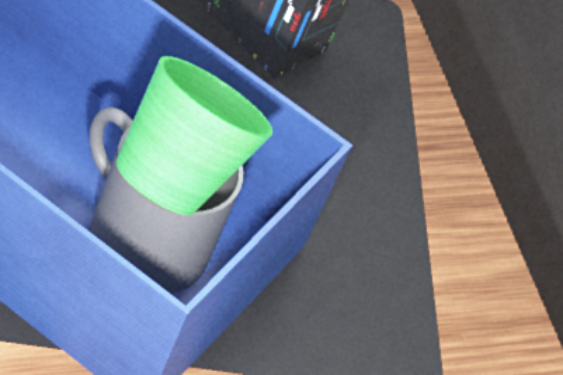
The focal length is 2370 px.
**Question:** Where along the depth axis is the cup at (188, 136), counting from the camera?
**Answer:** 1.54 metres

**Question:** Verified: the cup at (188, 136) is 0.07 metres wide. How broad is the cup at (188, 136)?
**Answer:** 0.07 metres

